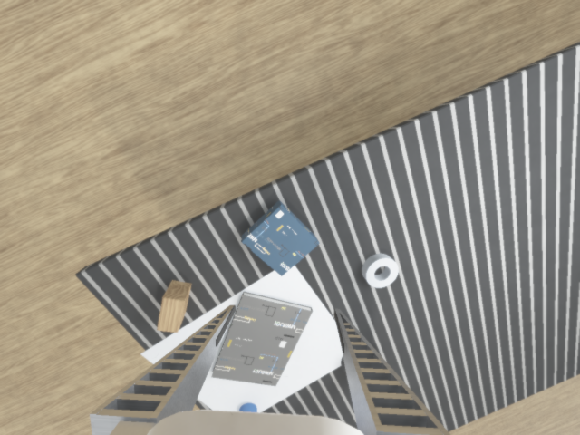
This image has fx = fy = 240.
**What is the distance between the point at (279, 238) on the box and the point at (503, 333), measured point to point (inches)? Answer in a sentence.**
The direct distance between the point at (279, 238) on the box and the point at (503, 333) works out to 24.1in.

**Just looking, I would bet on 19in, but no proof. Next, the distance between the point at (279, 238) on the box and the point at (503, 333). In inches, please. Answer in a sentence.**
The distance from the point at (279, 238) on the box to the point at (503, 333) is 24.1in.

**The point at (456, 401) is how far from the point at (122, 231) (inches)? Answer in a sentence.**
From the point at (122, 231) to the point at (456, 401) it is 50.9in.

